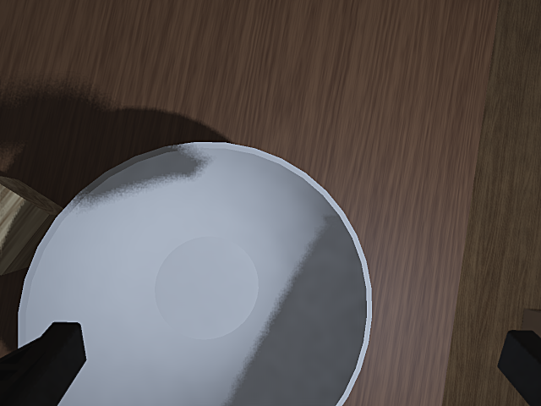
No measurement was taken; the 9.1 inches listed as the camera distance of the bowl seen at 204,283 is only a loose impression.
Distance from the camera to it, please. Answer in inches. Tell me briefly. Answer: The bowl seen at 204,283 sits 9.2 inches from the camera.
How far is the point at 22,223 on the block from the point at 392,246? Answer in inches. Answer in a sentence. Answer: The 3D distance between the point at 22,223 on the block and the point at 392,246 comes to 9.4 inches.
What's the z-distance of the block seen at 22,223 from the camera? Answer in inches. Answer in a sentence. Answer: The z-distance from the camera to the block seen at 22,223 is 7.1 inches.
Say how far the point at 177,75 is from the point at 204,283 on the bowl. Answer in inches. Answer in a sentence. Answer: In the real scene, the point at 204,283 on the bowl and the point at 177,75 are separated by 5.6 inches, point to point.
